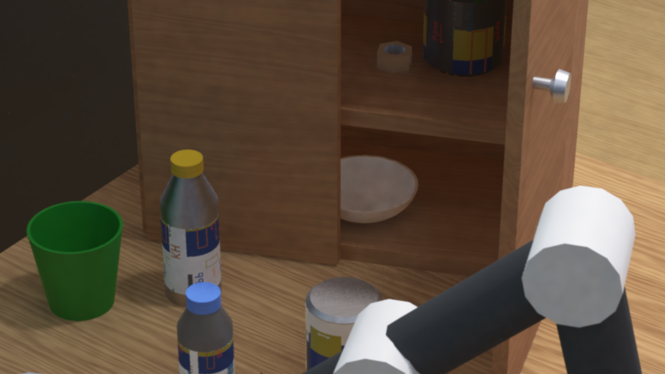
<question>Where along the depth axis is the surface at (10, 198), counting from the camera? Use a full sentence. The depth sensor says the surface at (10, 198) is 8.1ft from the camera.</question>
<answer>The camera is separated from the surface at (10, 198) by 8.1ft.</answer>
